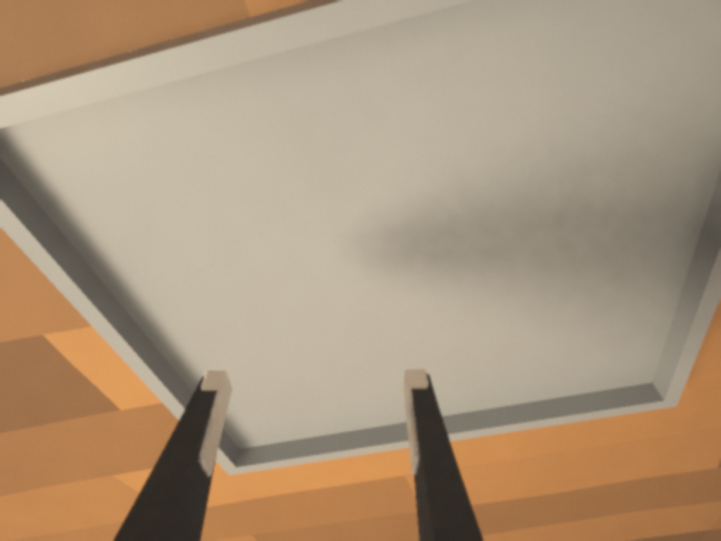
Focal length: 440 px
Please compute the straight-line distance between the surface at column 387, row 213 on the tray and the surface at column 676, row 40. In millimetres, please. Roughly 86 millimeters.
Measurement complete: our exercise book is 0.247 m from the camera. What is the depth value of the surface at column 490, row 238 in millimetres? Roughly 148 millimeters.
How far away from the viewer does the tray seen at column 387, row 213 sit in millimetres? Roughly 141 millimeters.
